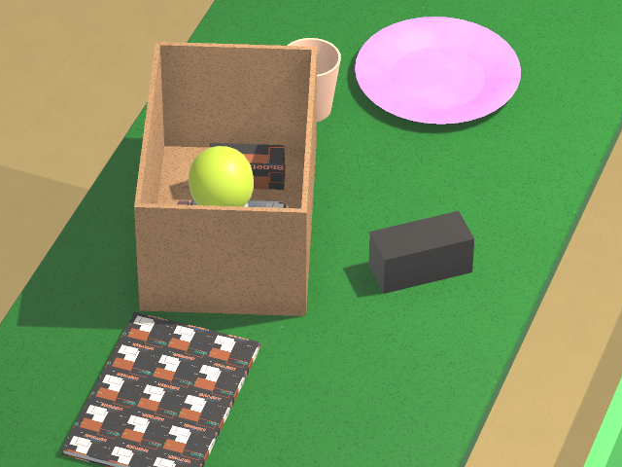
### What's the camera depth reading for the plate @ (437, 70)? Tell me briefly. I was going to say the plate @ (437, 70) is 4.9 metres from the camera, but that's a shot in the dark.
Looks like 3.64 metres.

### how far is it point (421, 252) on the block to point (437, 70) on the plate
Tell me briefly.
approx 0.4 metres

